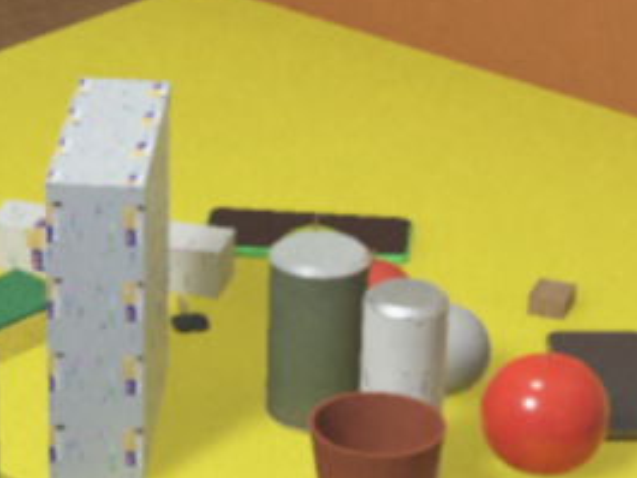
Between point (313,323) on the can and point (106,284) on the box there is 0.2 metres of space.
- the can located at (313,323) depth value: 2.32 metres
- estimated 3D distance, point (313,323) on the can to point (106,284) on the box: 0.2 metres
